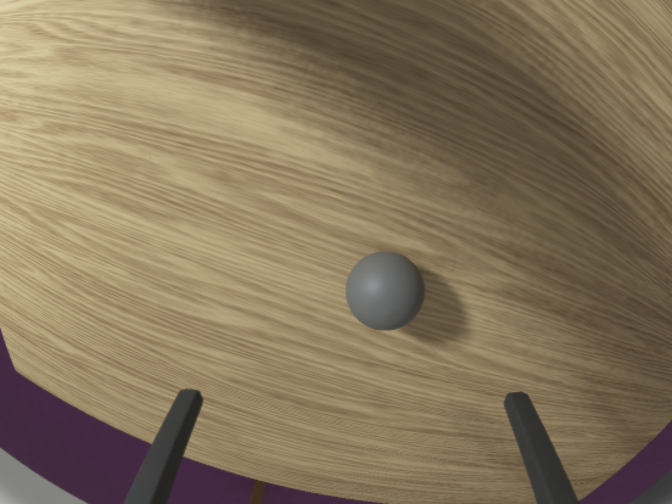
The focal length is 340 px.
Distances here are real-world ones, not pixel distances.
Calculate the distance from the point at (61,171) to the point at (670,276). approximately 44.2 cm
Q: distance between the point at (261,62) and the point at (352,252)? approximately 10.8 cm
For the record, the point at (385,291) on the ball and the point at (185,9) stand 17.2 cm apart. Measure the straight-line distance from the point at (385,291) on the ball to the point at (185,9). 17.2 cm
